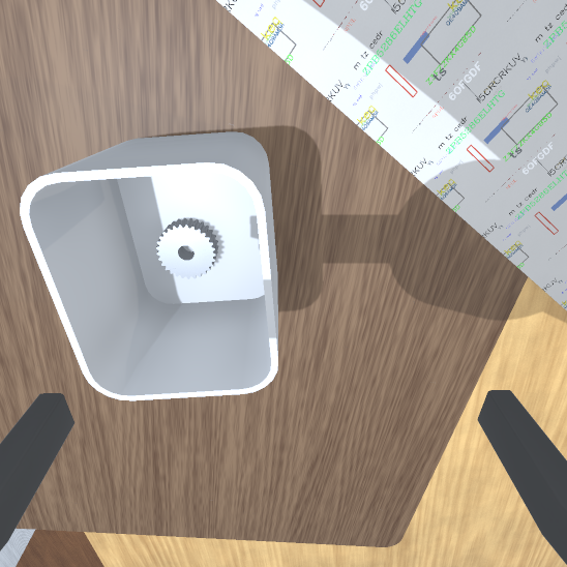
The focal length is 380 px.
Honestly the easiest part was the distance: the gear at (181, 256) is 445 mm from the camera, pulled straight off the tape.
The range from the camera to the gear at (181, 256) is 445 mm.
